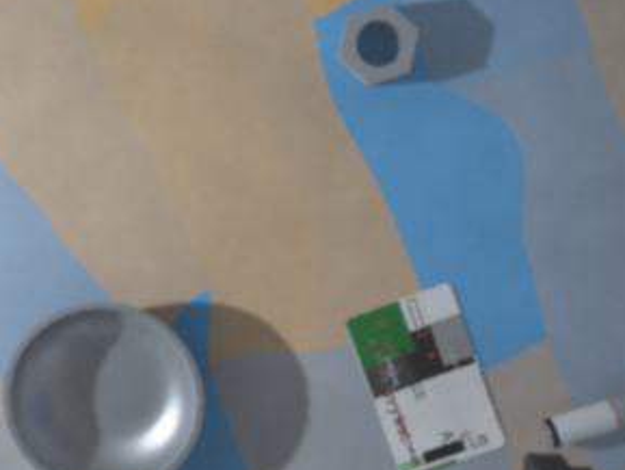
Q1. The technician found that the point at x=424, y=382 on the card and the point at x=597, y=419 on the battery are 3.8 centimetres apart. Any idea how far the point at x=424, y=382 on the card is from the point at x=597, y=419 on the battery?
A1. 3.8 centimetres

